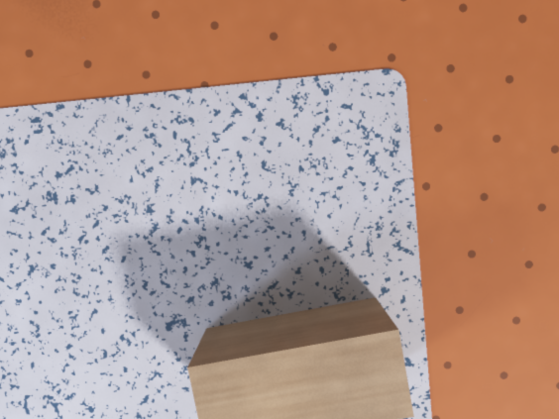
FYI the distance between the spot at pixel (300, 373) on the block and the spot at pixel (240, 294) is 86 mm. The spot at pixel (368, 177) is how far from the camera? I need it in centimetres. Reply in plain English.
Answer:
The camera is 33.6 centimetres from the spot at pixel (368, 177).
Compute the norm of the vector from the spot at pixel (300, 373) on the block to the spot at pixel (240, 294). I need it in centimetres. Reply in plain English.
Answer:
That's given as 8.6 centimetres.
